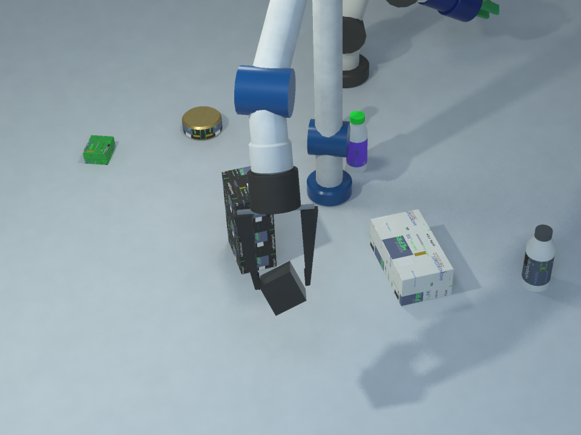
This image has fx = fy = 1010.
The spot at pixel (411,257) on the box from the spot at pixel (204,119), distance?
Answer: It comes to 62 cm.
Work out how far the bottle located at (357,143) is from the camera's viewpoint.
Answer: Somewhere near 201 cm.
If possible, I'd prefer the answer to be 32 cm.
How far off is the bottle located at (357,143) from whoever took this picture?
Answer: 201 cm.
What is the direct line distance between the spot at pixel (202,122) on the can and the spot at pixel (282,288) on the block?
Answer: ~78 cm
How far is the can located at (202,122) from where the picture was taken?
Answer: Close to 215 cm.
